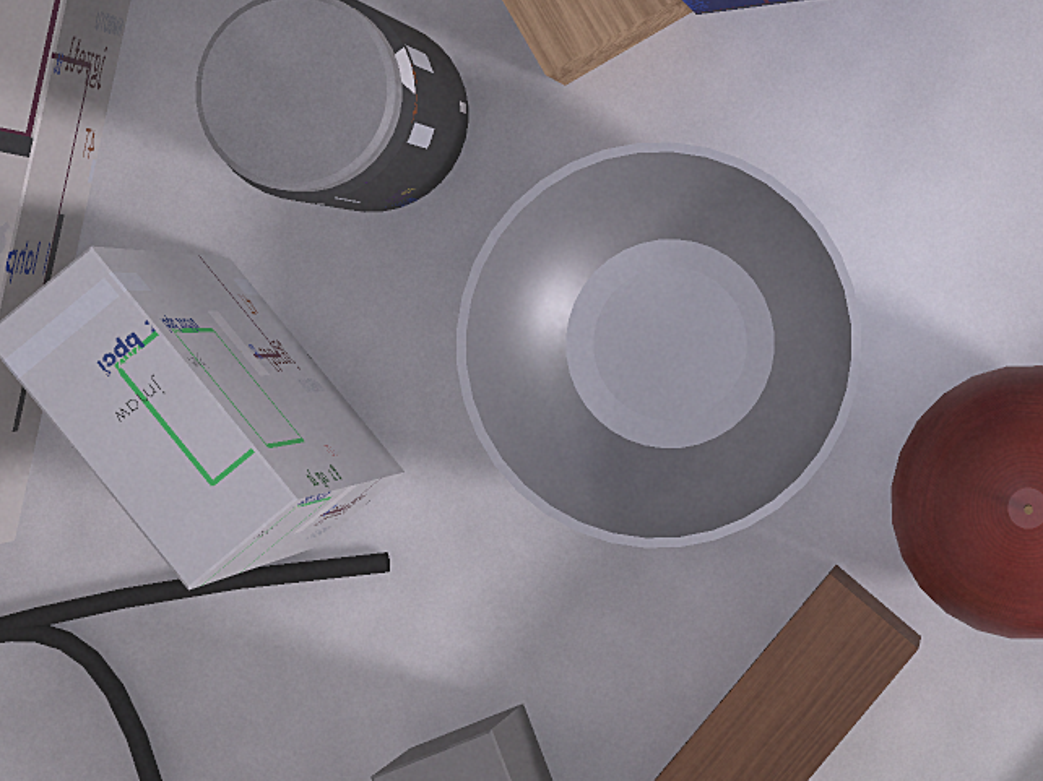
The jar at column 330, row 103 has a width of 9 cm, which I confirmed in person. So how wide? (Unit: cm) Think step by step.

Real span ~ 9.0 cm (given)
No estimate is needed, so the answer is 9.0 cm.
